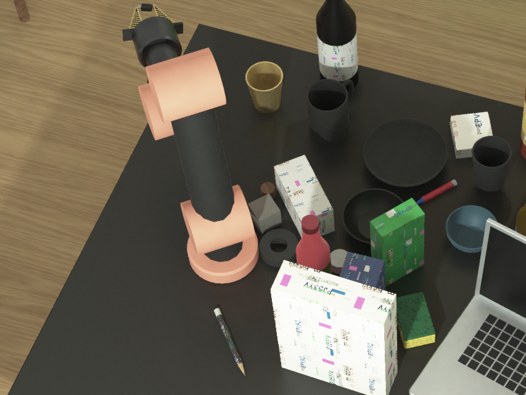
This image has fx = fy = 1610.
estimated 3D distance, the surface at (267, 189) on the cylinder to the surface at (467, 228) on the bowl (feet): 1.3
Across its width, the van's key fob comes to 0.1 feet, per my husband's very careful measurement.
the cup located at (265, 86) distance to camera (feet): 10.4
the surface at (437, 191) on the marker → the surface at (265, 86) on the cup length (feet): 1.4
